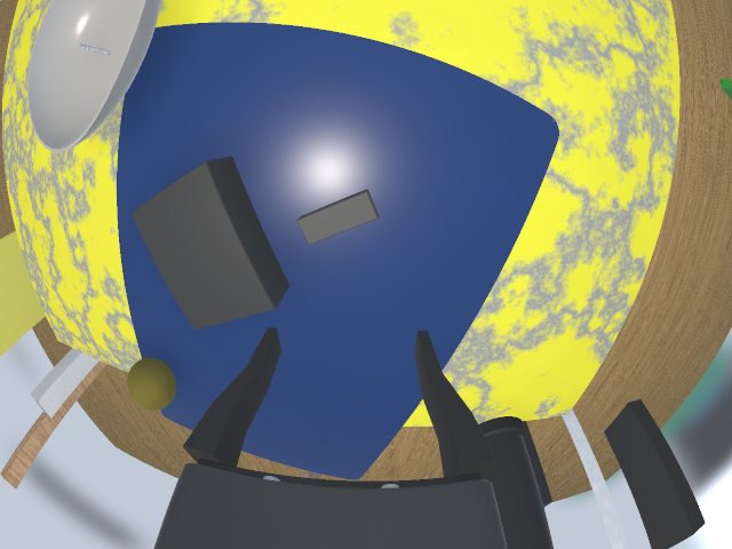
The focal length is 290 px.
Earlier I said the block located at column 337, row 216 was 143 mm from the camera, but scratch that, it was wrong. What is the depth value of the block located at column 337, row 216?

188 mm

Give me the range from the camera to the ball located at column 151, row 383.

245 mm

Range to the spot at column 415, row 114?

164 mm

